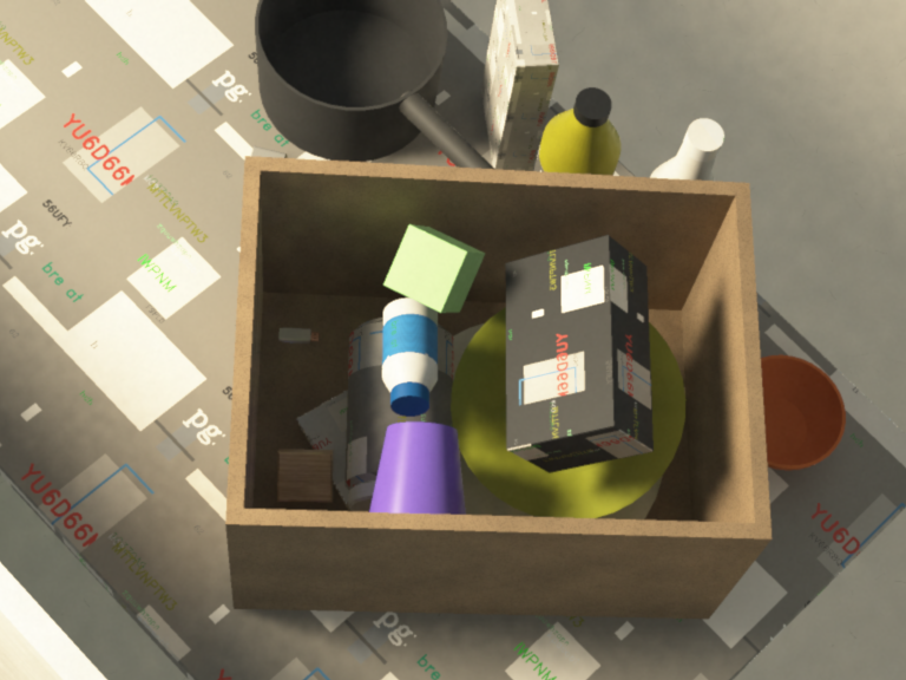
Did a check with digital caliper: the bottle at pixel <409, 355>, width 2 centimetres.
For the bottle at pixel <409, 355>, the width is 2 centimetres.
